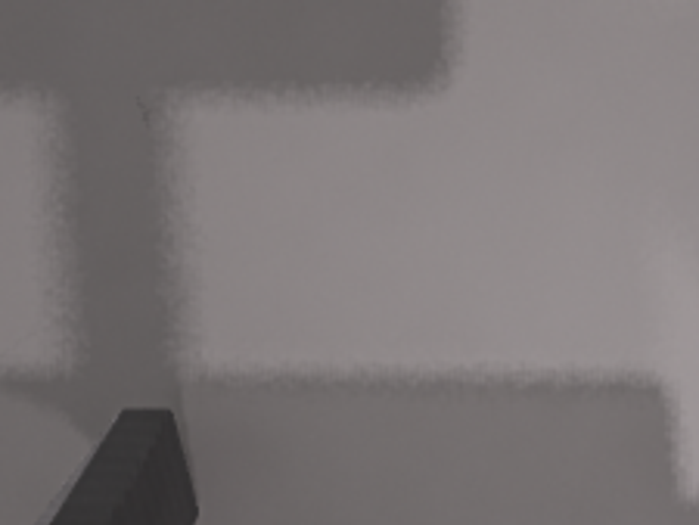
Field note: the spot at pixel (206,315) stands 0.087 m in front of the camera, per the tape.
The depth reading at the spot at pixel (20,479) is 0.092 m.
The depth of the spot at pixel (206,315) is 0.087 m.
